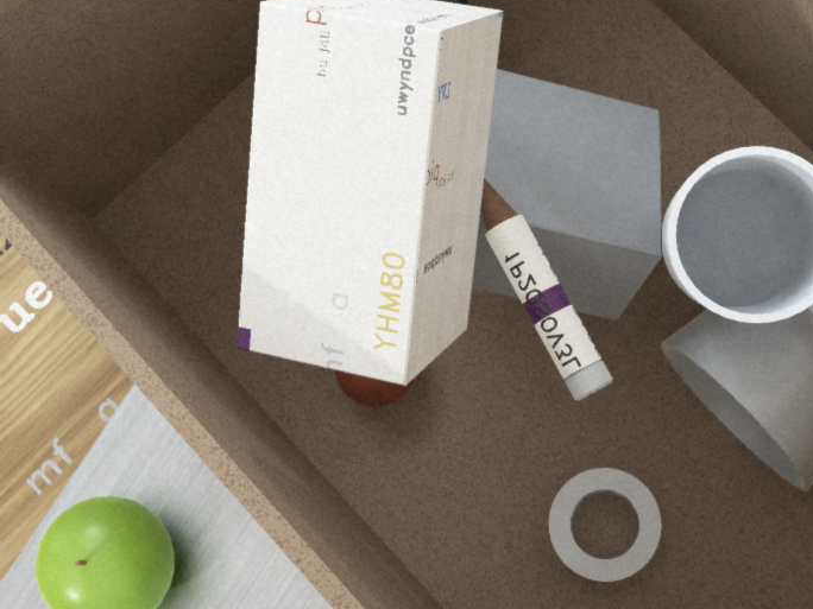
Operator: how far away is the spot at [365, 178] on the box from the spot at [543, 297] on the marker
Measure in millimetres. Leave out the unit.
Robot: 101
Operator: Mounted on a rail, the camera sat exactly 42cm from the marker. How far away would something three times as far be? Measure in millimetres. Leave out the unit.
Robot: 1260
